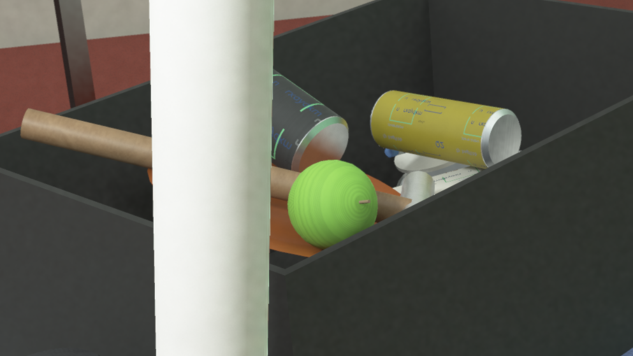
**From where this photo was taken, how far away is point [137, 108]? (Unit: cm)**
Approximately 129.4 centimeters.

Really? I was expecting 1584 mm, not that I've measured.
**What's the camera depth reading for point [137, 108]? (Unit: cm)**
Approximately 129.4 centimeters.

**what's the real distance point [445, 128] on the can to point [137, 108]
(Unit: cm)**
Approximately 27.9 centimeters.

